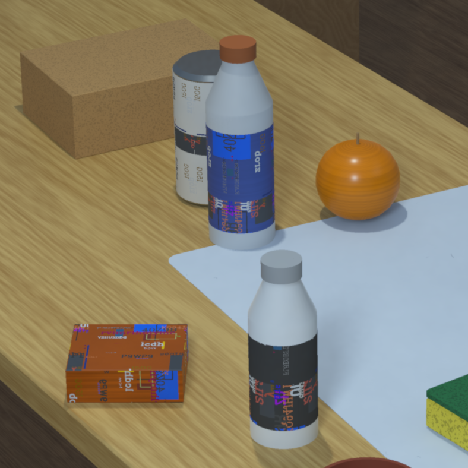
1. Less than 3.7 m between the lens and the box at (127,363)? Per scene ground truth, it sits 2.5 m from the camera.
yes
